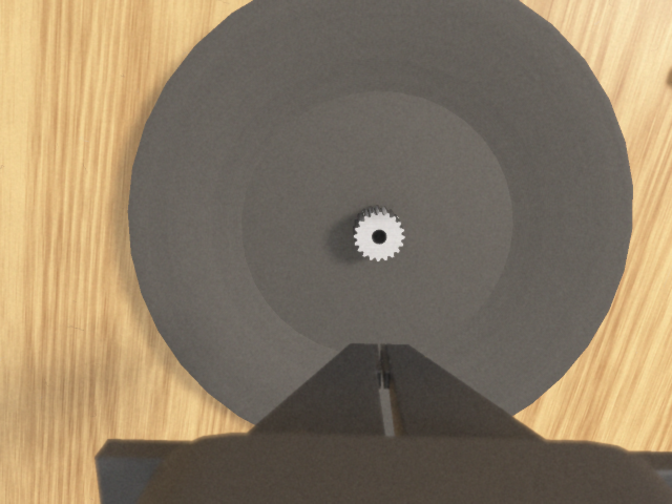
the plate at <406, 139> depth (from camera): 0.27 m.
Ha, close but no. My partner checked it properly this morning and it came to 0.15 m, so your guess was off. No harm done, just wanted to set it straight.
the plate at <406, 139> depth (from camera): 0.15 m.
